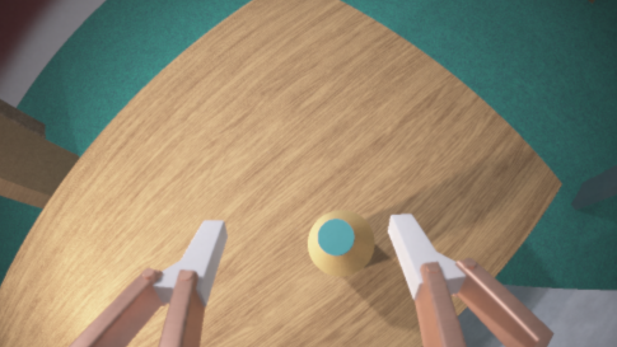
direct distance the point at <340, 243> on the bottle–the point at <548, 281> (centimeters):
147.4
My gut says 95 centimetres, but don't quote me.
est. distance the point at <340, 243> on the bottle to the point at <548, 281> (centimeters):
147.4
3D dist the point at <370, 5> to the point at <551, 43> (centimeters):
136.6
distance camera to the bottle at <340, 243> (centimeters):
22.1
